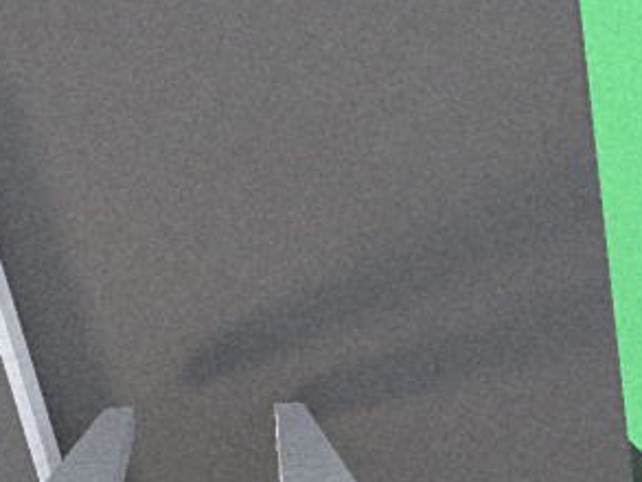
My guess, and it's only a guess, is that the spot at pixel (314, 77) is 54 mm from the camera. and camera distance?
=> around 114 mm
